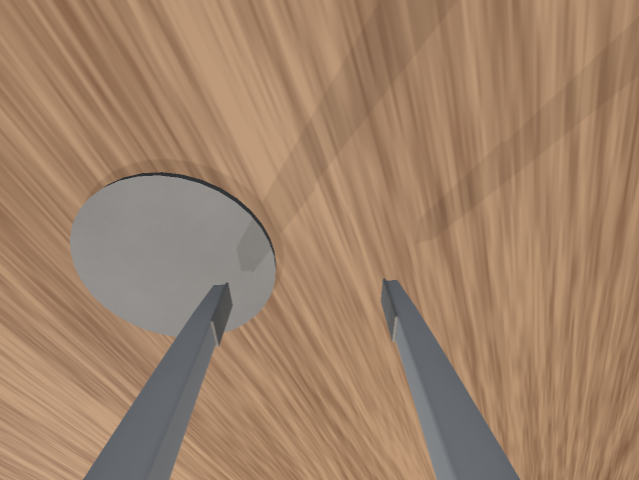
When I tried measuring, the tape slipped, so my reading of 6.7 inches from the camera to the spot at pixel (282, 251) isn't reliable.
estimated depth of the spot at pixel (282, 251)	6.1 inches
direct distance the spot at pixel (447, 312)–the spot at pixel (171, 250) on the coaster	5.9 inches
